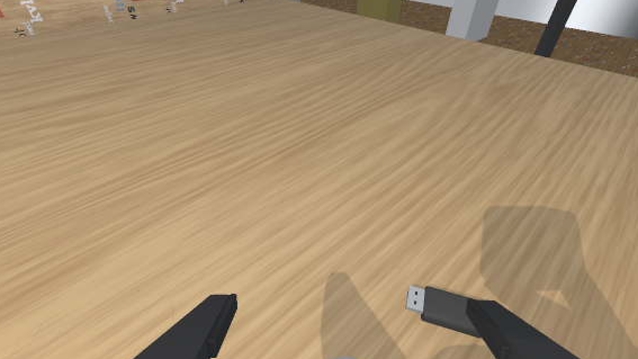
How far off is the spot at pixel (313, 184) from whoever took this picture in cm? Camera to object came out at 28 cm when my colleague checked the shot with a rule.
28 cm.

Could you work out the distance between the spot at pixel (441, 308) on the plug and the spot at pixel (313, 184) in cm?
14.5 cm.

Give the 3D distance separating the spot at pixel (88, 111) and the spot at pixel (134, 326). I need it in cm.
31.5 cm.

